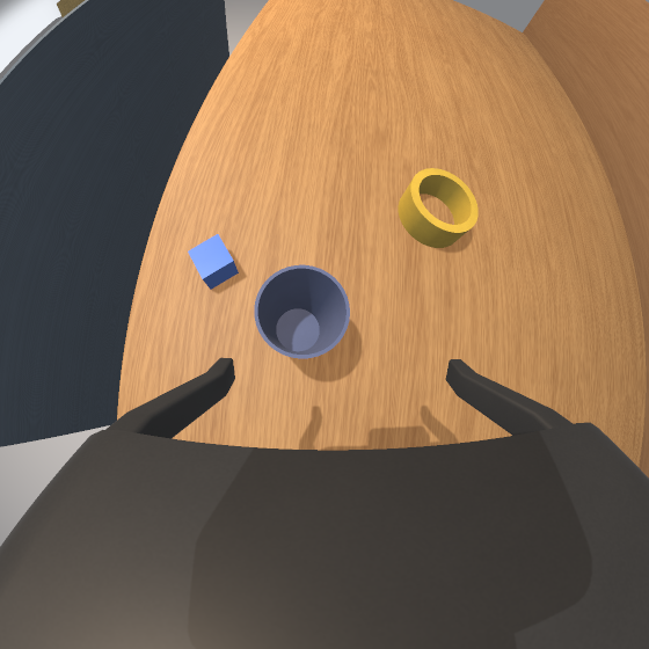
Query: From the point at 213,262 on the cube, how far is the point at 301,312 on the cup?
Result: 11.1 cm
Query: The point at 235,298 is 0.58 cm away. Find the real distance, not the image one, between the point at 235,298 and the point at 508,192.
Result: 46.6 cm
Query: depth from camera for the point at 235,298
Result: 0.58 cm can't be right. It looks like about 33.7 cm.
